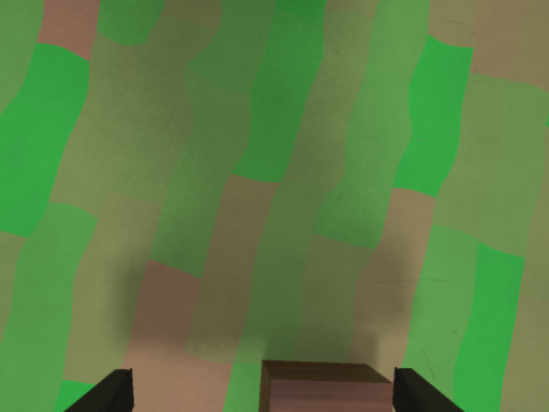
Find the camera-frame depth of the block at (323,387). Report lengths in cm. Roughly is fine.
17
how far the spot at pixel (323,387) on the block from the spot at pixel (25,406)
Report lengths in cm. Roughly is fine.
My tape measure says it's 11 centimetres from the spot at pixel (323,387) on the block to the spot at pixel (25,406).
11
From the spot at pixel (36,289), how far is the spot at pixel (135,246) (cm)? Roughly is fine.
4
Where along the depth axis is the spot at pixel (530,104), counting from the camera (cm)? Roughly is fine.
22
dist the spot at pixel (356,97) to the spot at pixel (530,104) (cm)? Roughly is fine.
8
